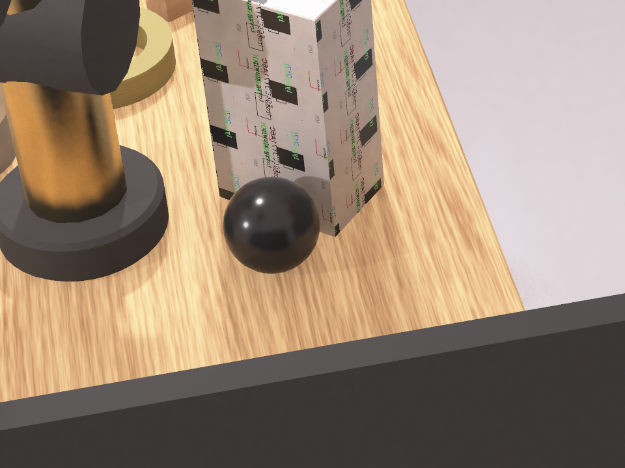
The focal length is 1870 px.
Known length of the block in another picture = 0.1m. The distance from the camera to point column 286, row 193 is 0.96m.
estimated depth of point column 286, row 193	0.96m
